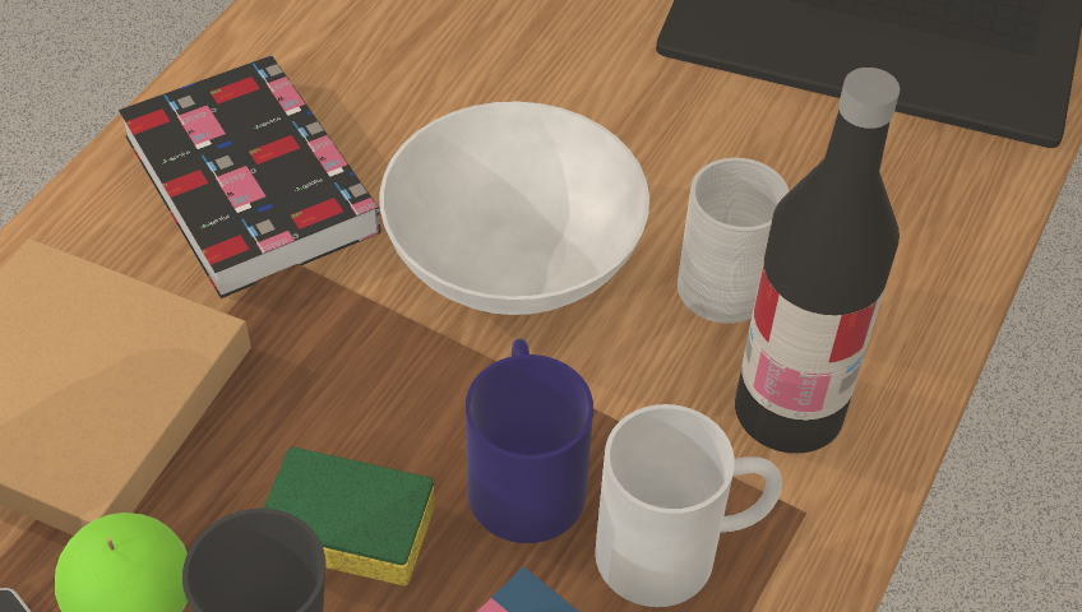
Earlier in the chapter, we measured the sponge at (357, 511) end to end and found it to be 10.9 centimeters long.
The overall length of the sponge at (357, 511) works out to 10.9 centimeters.
